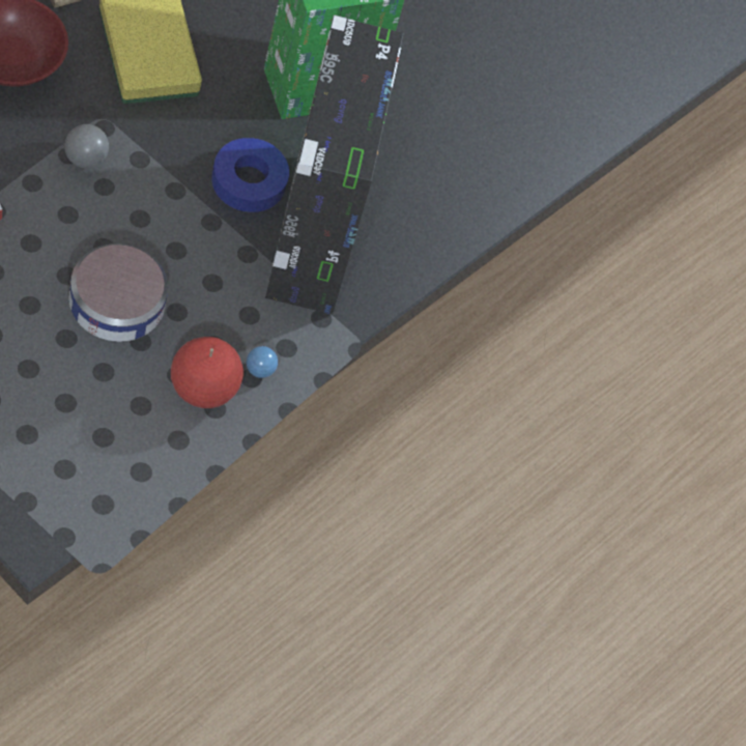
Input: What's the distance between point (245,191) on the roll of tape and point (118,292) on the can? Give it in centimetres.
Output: Approx. 17 centimetres.
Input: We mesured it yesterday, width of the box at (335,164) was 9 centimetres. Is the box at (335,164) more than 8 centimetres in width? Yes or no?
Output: Yes.
